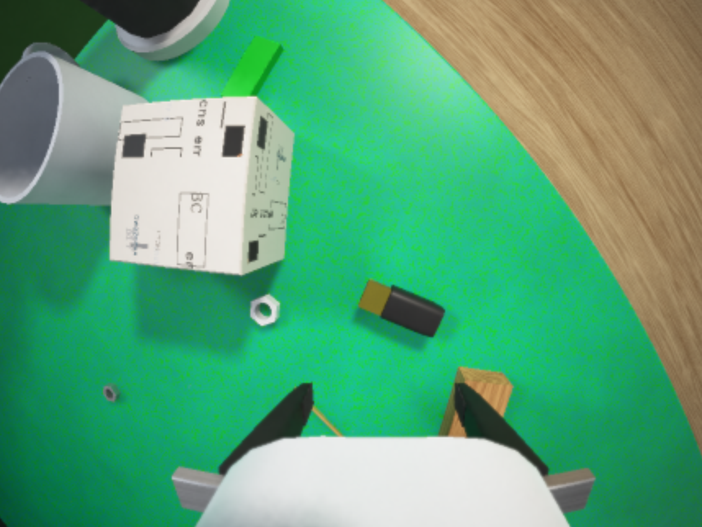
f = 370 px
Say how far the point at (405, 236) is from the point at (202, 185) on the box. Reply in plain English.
Measured in 3D, the distance from the point at (202, 185) on the box to the point at (405, 236) is 4.6 in.

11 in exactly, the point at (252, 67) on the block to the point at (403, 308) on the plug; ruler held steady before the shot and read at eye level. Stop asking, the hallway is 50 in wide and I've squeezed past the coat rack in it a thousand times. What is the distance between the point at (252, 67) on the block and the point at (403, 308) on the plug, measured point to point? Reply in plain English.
Between the point at (252, 67) on the block and the point at (403, 308) on the plug, the distance is 11 in.

